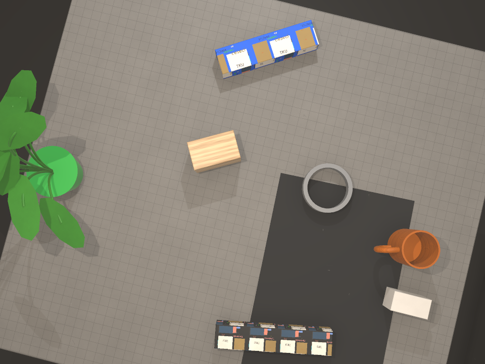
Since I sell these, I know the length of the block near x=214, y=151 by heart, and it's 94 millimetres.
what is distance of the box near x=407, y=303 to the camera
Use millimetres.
approx. 1112 millimetres
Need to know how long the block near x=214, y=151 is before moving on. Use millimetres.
94 millimetres
